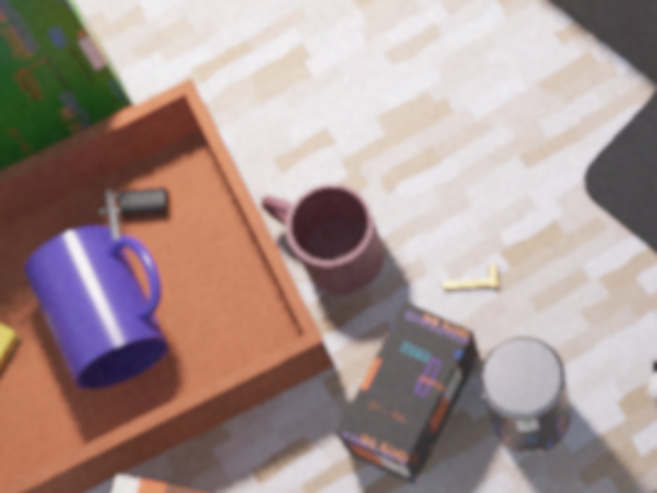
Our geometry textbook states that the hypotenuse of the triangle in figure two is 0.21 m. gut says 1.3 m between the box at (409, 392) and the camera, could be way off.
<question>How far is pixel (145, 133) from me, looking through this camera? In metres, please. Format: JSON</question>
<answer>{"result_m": 1.72}</answer>
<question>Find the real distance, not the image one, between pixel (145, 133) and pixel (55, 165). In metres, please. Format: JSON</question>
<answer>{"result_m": 0.08}</answer>
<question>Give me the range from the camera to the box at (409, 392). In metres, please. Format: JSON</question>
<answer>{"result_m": 1.57}</answer>
